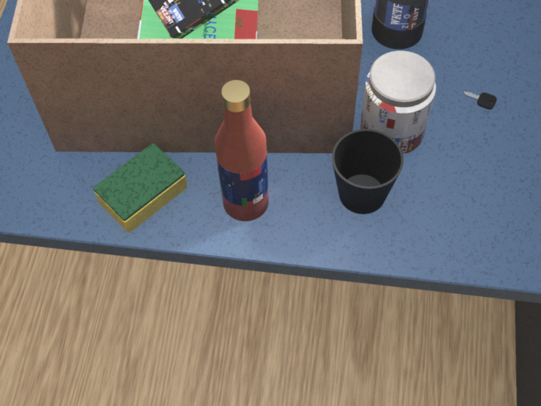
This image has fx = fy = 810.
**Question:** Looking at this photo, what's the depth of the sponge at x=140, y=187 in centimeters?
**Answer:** about 103.2 cm

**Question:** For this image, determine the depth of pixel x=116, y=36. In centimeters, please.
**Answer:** about 120.7 cm

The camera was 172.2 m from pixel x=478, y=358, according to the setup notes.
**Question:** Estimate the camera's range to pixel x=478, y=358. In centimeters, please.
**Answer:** It looks closer to 172.2 cm, so I'd double-check that 172.2 m.

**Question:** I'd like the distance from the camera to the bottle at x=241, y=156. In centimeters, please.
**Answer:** about 92.3 cm

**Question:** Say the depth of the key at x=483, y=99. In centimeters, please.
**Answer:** about 113.4 cm

